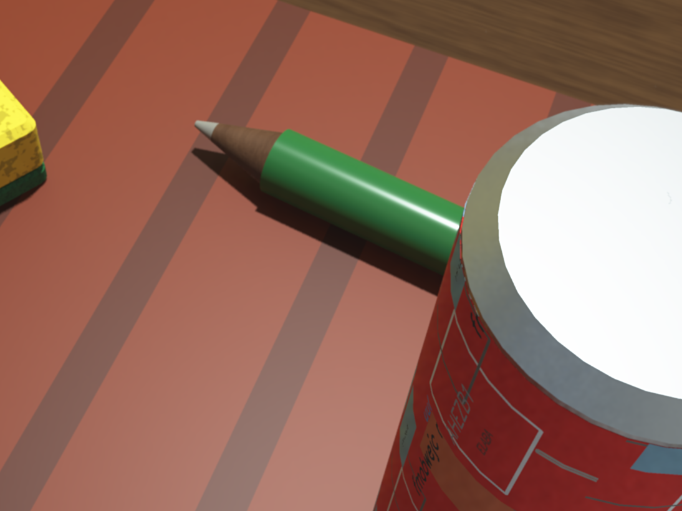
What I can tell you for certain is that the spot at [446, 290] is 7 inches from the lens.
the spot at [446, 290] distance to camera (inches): 7
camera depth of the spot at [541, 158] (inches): 7
